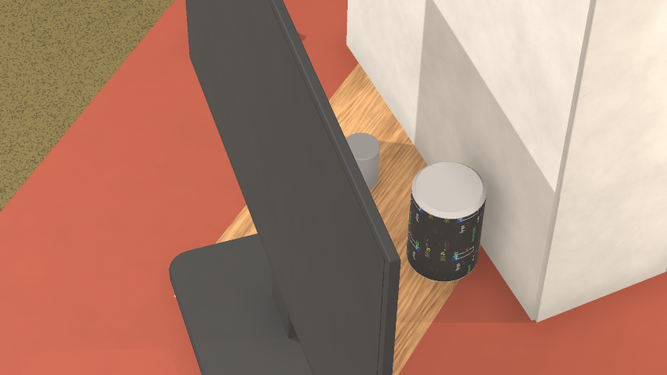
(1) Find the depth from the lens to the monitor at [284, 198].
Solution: Around 1.37 meters
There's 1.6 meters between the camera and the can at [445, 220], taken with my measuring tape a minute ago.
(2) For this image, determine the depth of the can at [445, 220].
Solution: 1.6 meters
